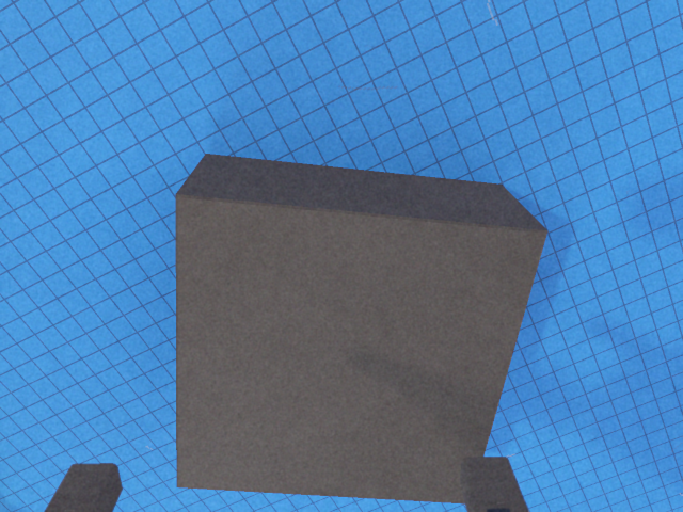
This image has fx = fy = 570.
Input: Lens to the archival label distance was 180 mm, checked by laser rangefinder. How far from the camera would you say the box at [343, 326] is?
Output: about 210 mm
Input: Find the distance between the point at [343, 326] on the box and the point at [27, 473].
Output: about 217 mm
